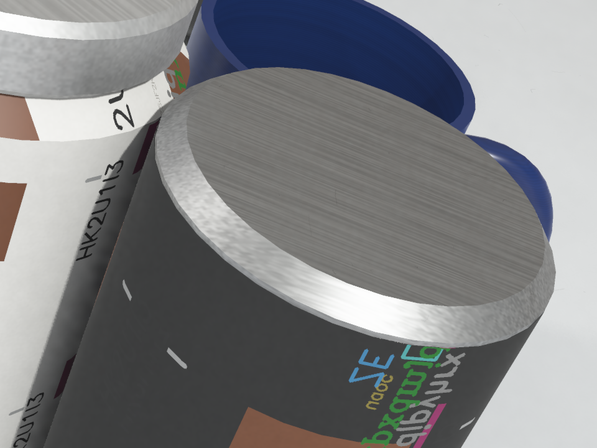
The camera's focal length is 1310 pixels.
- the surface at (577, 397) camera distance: 38.9 cm.
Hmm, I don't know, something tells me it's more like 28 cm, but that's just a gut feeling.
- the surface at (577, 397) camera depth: 38.9 cm.
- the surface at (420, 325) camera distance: 20 cm.
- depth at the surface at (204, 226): 20.2 cm.
